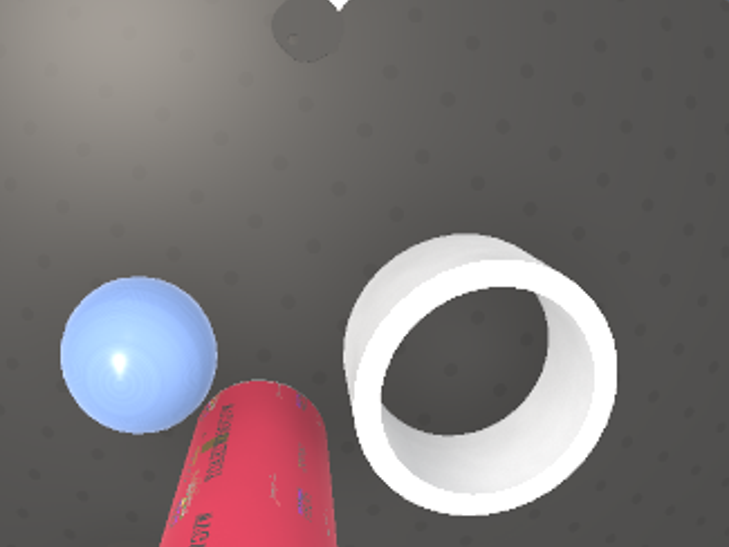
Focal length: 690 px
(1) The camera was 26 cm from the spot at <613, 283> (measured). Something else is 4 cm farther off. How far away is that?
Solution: 30 cm
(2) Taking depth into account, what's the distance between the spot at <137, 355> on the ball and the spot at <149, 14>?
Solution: 11.9 cm
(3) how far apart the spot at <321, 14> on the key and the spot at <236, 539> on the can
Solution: 16.9 cm
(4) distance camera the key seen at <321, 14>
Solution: 22.4 cm
